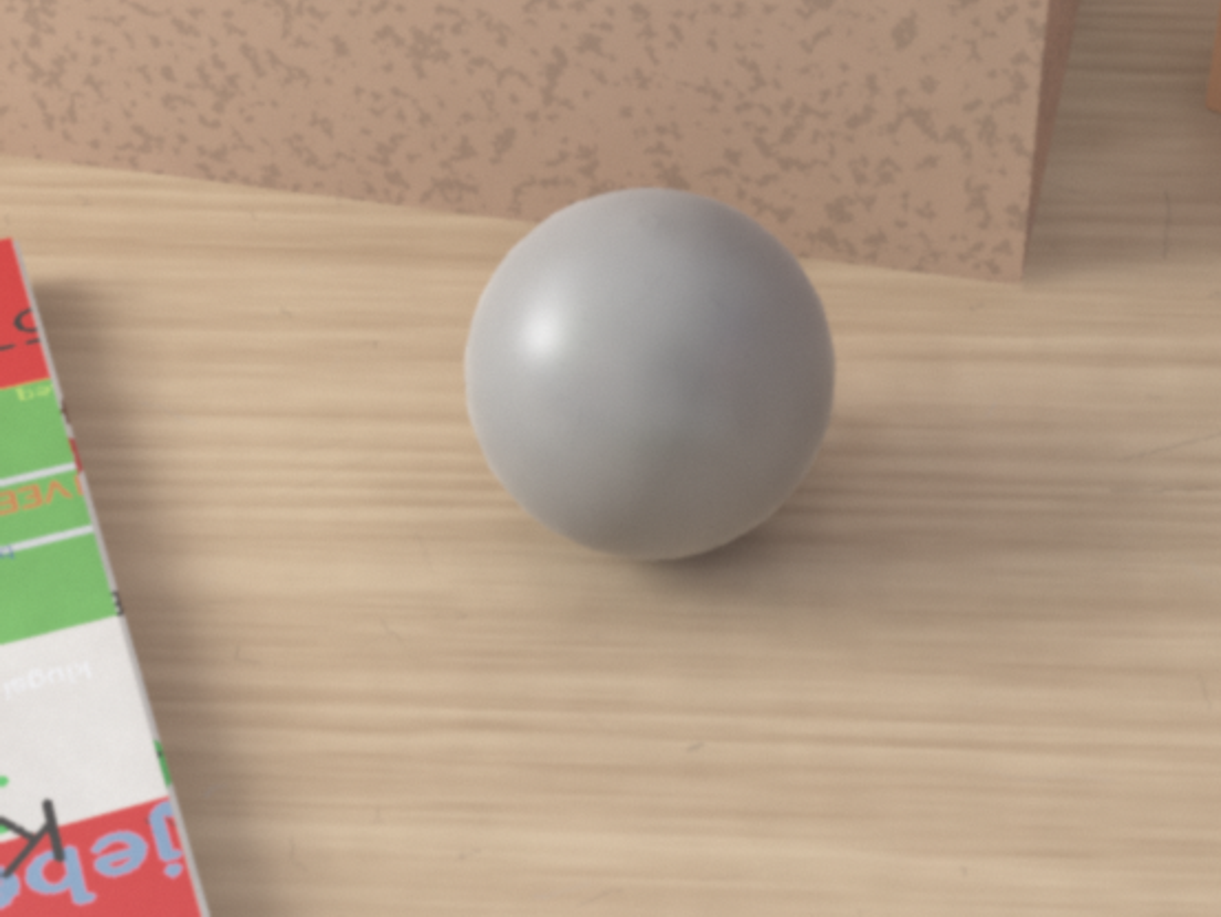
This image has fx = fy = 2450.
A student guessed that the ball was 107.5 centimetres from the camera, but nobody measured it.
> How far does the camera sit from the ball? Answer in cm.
34.7 cm.
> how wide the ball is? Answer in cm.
5.5 cm.
